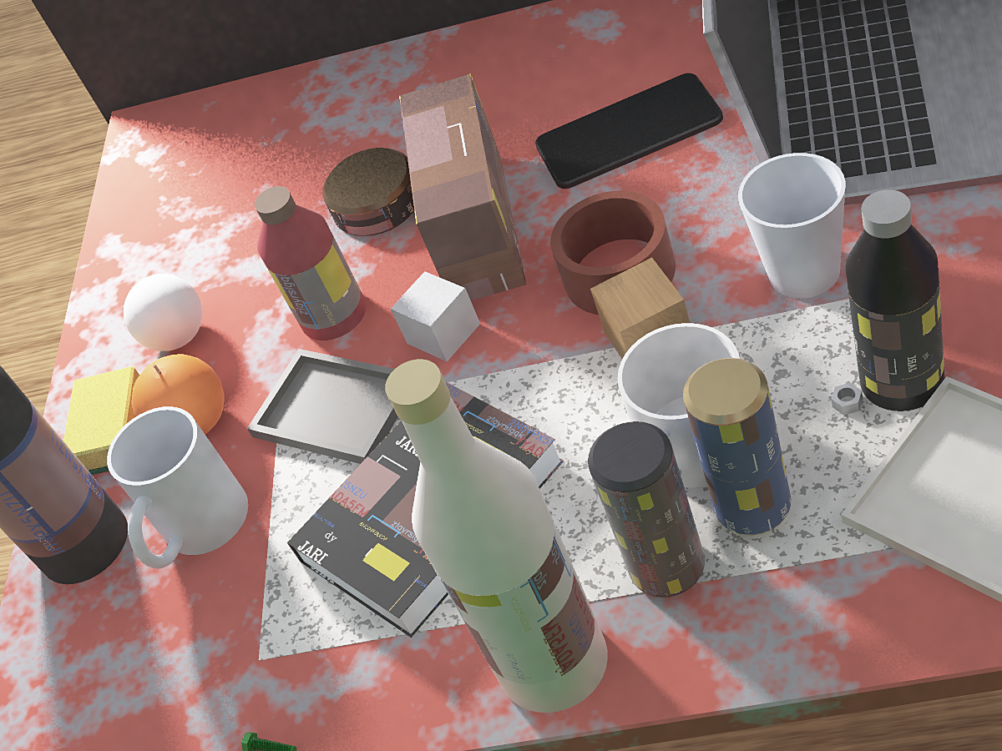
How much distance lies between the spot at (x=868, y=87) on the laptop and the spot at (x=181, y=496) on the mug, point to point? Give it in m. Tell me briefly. Roughly 0.658 m in a straight line.
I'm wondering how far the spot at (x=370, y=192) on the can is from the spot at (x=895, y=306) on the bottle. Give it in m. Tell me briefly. Straight line: 0.515 m.
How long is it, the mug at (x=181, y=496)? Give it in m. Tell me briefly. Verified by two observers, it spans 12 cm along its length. It's 0.12 m.
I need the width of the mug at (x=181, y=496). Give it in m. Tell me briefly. 0.077 m wide.
